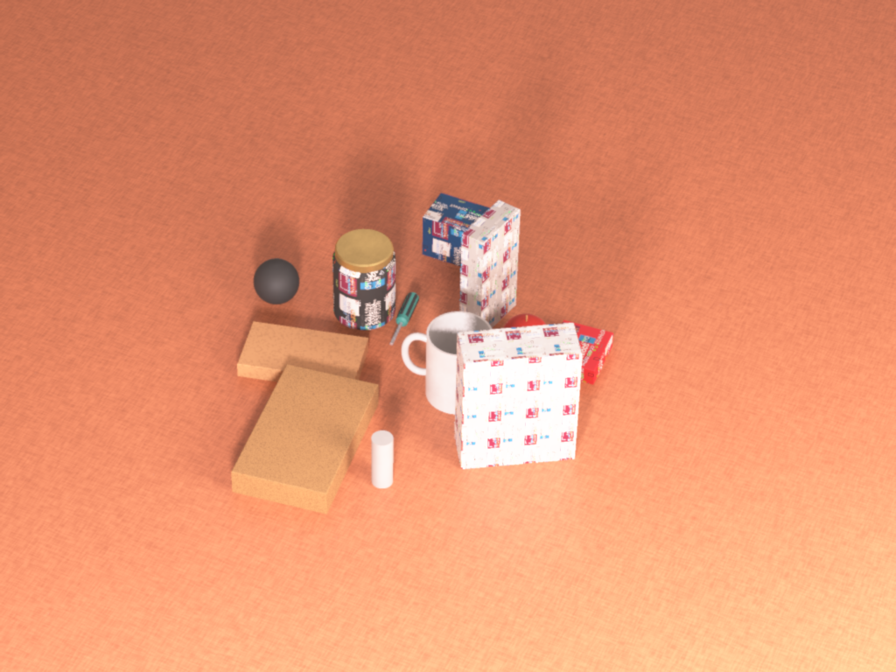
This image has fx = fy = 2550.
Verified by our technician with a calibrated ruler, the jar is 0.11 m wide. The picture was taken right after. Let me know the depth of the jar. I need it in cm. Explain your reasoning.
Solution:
Real span = 11.0 cm, as given
Edge pixels: (332, 279), (395, 279)
Span in pixels = 395 - 332 = 63 px
Distance from the camera = focal length * real span / span in pixels = 2550 * 11.0 / 63 = 445.2 cm
